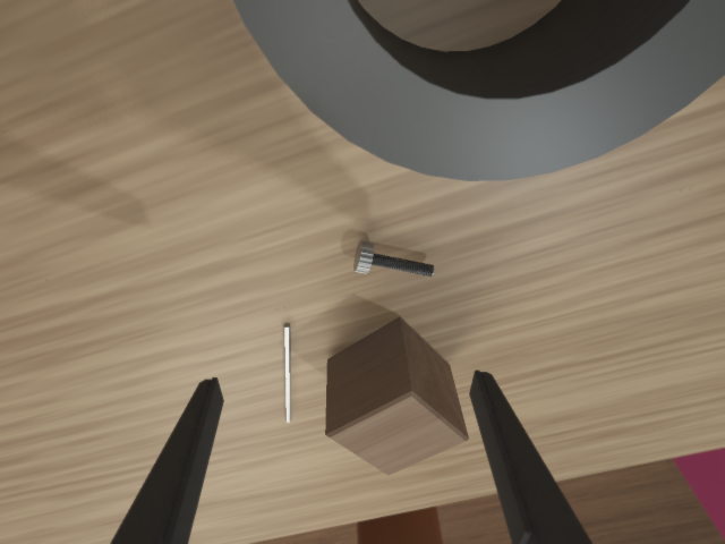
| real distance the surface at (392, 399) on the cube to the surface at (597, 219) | 10.3 cm |
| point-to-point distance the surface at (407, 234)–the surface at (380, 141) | 7.4 cm |
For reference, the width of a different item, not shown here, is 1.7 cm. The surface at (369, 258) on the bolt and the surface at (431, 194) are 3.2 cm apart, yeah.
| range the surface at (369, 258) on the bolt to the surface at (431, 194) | 3.2 cm |
